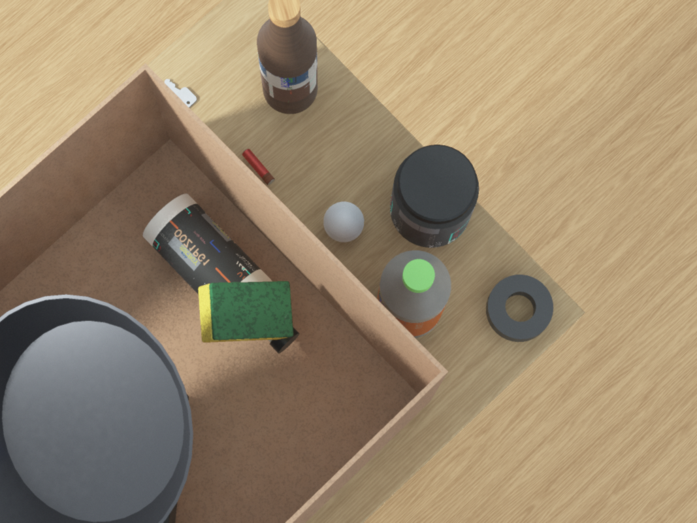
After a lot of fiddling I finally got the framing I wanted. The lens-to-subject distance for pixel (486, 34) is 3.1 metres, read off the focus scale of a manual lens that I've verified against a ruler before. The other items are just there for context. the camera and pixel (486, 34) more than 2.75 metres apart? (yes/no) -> Yes
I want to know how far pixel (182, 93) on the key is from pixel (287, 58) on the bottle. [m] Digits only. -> 0.24
